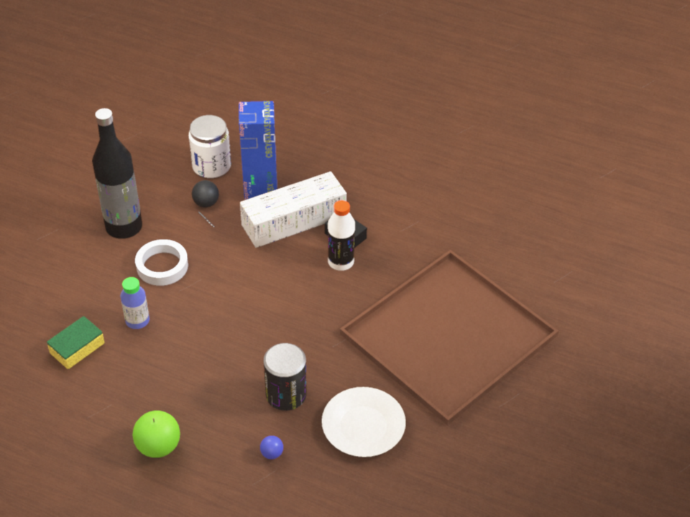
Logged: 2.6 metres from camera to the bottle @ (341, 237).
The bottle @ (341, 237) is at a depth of 2.6 metres.
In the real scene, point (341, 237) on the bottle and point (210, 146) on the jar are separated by 0.4 metres, point to point.
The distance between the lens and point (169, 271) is 2.6 metres.
